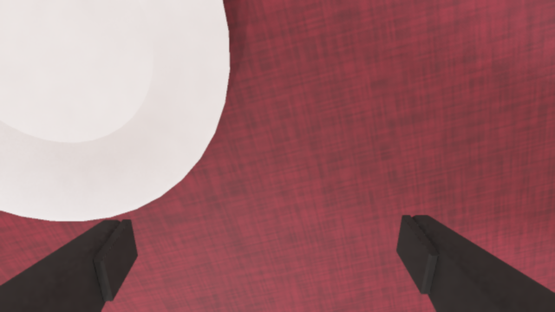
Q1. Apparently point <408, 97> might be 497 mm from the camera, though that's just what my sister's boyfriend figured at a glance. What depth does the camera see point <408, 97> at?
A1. The depth is 174 mm.

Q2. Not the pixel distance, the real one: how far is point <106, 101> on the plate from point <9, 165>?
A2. roughly 63 mm

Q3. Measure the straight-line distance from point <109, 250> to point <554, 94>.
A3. About 220 mm, straight-line.

